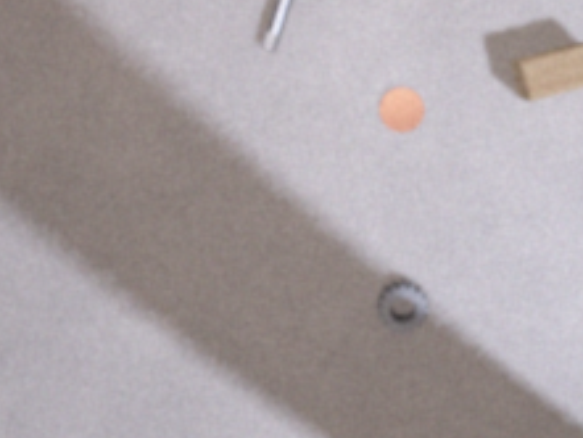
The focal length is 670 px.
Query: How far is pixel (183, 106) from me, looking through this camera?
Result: around 38.6 centimeters
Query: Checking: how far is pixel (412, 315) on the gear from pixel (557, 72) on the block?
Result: around 15.9 centimeters
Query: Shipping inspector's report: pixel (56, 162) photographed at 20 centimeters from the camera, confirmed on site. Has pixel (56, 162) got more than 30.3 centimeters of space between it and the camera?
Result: no
